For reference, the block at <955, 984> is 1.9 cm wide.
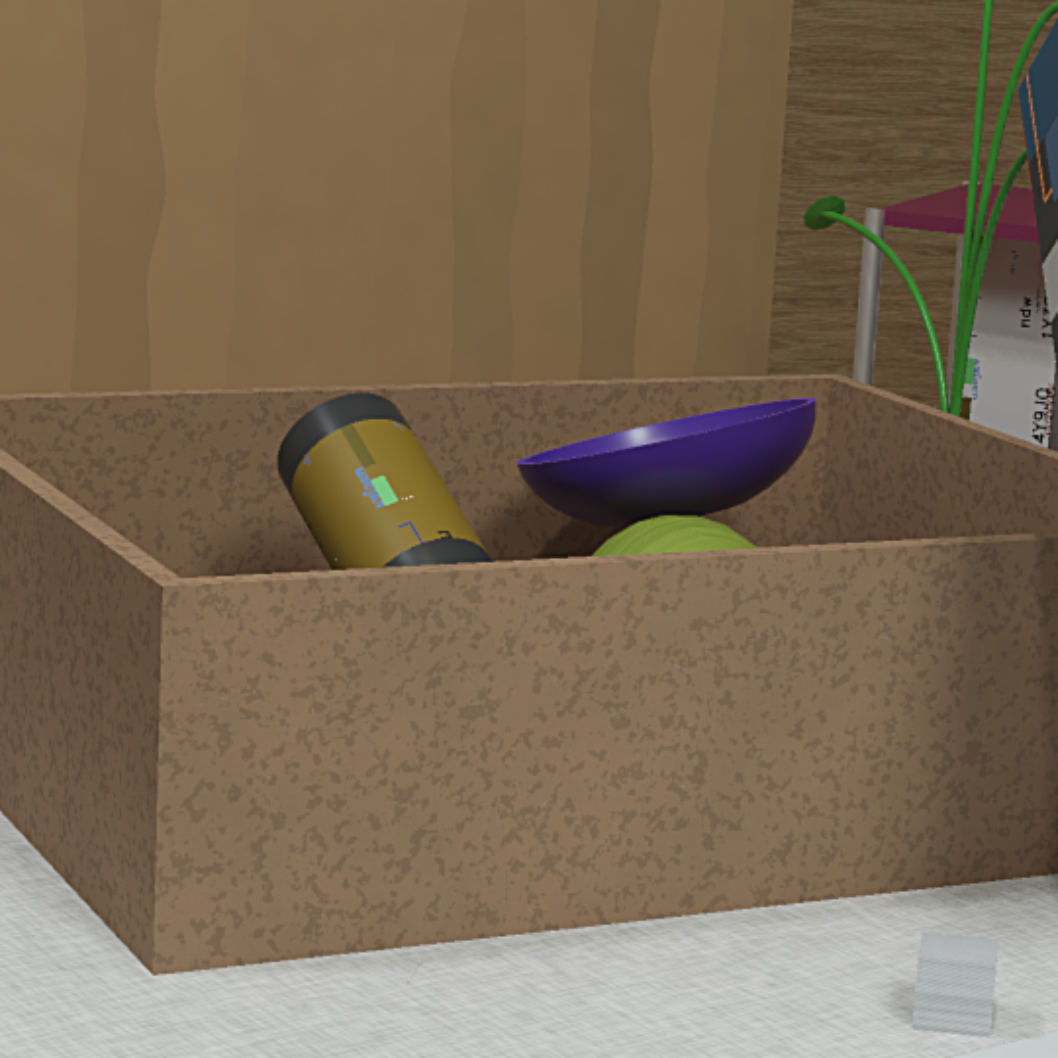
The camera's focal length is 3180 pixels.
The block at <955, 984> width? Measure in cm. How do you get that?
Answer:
Actual size ≈ 1.9 cm (from the question)
So the width is 1.9 cm.
